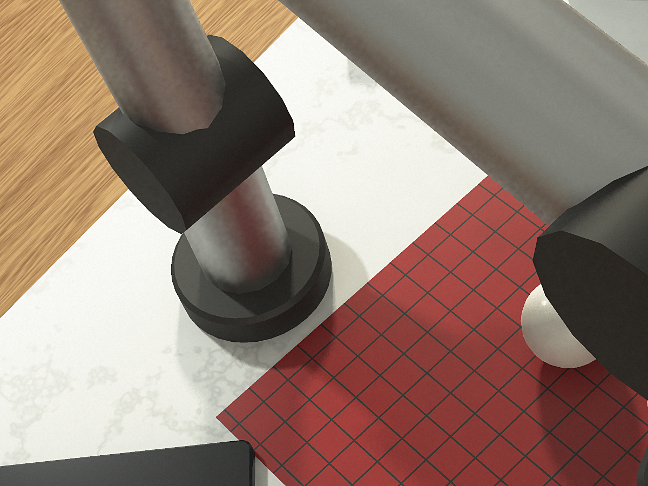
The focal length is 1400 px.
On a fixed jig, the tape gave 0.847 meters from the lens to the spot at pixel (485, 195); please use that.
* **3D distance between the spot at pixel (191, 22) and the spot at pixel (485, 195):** 0.251 meters.
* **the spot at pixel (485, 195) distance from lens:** 0.847 meters.
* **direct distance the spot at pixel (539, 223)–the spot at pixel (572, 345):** 0.113 meters.
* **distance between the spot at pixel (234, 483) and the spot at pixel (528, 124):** 0.411 meters.
